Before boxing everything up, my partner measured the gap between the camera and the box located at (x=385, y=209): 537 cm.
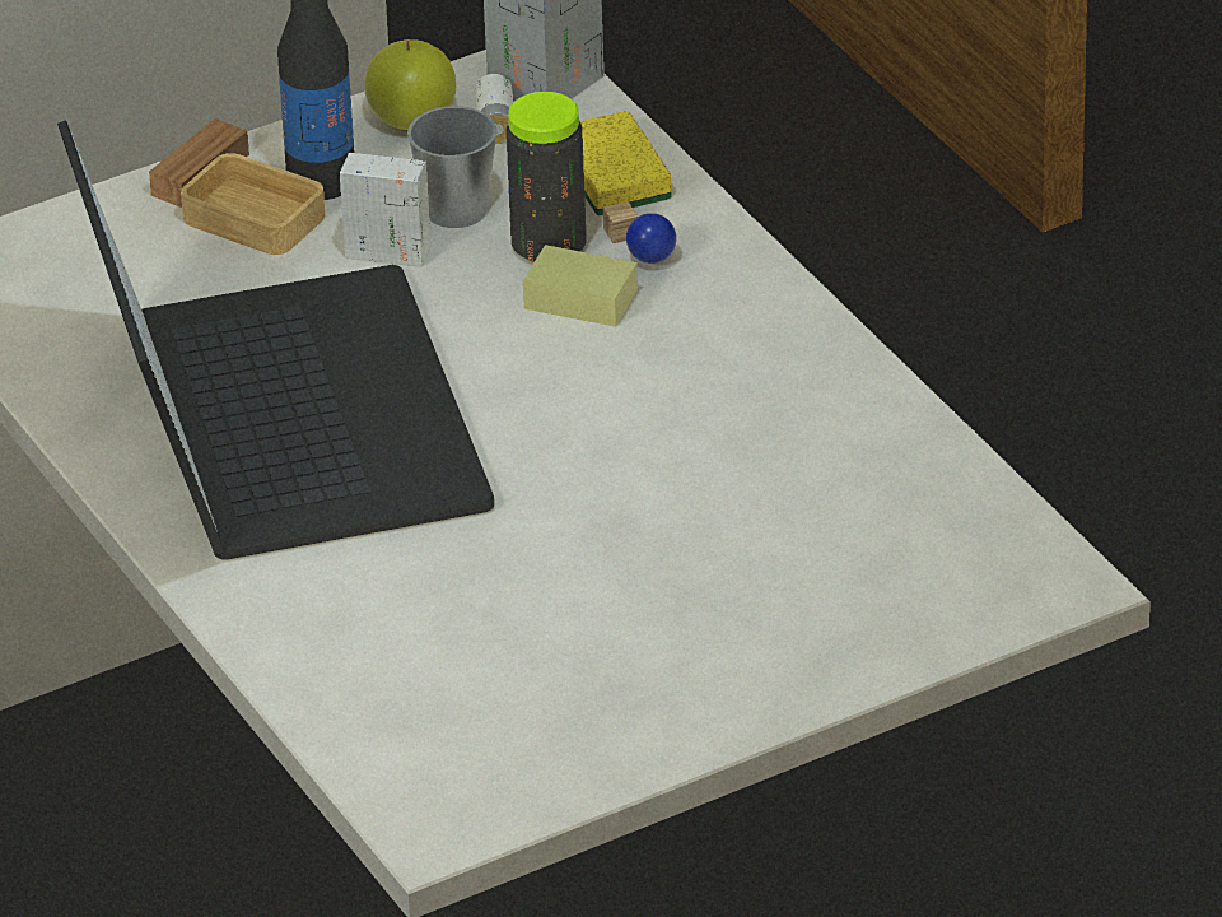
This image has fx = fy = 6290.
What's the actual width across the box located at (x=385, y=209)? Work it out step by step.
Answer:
Distance from the camera ≈ 537.0 cm (your figure)
Edge pixels: (343, 209), (428, 209)
Size in the image = 428 - 343 = 85 px
Physical size = distance from the camera × size in the image / focal length = 537.0 × 85 / 6290 = 7.3 cm
